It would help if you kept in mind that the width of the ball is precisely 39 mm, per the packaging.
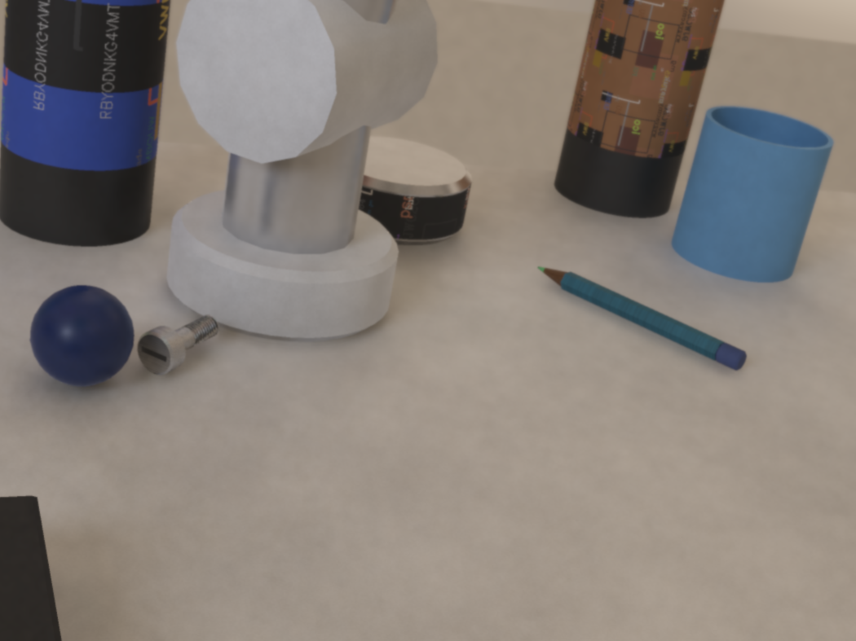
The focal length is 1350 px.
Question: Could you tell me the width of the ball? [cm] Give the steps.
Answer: Actual size: about 3.9 cm (as stated)
So the width is 3.9 cm.
